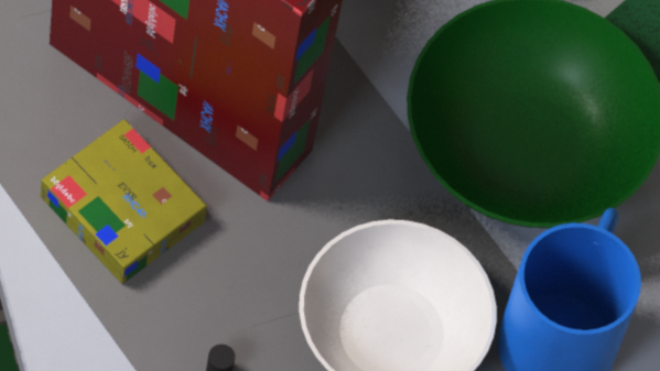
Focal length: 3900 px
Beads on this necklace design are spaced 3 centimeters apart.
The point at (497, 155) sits 270 centimeters from the camera.
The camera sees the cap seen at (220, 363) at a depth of 259 centimeters.
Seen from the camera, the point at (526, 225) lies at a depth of 262 centimeters.
